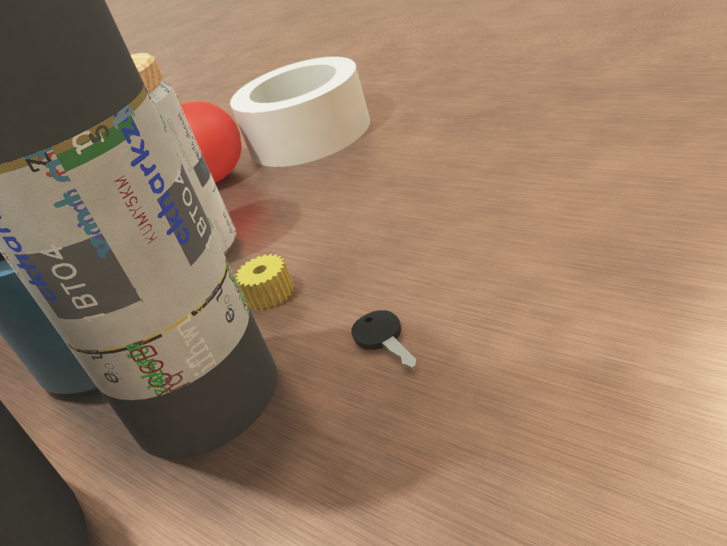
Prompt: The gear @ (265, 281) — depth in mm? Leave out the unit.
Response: 355

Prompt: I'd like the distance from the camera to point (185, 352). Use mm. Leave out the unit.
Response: 259

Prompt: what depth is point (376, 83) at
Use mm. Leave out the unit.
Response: 619

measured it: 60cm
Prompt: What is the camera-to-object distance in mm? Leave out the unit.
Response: 600

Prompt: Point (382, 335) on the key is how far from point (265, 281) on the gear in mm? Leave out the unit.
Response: 77

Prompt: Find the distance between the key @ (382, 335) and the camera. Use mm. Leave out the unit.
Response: 305

